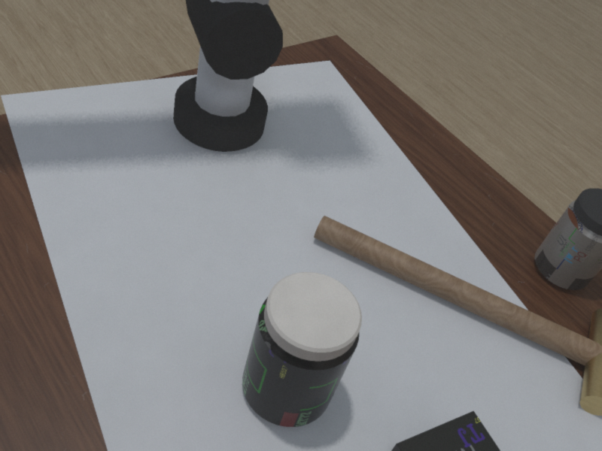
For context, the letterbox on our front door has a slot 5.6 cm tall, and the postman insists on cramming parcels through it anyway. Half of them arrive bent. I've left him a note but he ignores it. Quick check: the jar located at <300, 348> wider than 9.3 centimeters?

nope

